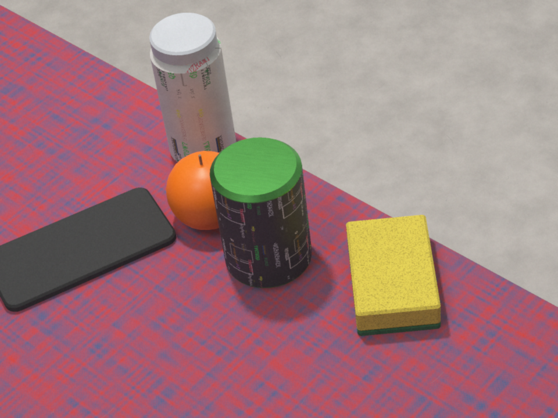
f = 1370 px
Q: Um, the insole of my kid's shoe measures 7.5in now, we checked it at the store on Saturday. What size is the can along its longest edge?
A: about 5in
